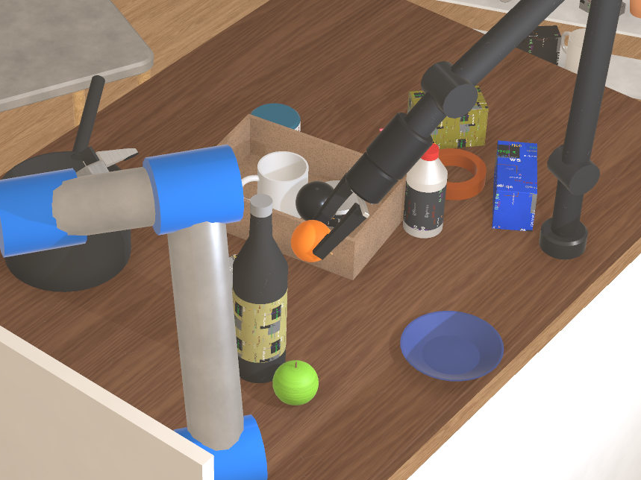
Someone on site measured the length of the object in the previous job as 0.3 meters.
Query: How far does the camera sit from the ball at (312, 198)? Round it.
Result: 2.9 meters
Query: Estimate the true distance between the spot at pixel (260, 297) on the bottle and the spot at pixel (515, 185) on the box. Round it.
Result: 0.5 meters
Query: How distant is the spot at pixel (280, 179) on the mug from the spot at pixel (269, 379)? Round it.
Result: 0.4 meters
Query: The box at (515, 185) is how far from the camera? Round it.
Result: 2.9 meters
